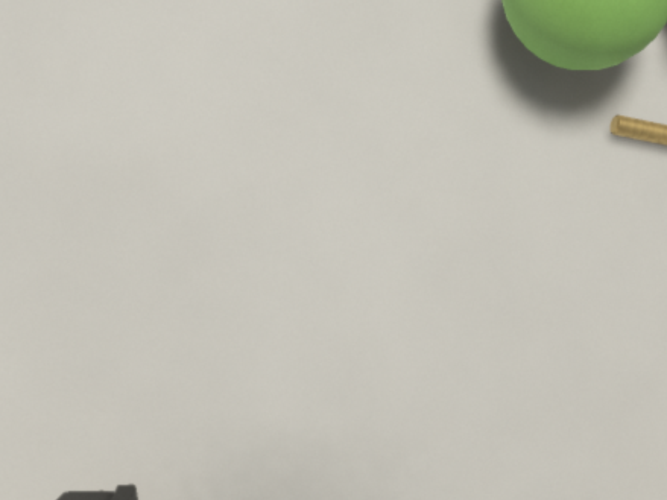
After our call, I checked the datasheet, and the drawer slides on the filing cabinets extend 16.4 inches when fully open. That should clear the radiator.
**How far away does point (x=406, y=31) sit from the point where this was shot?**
8.4 inches

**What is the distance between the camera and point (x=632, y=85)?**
8.6 inches

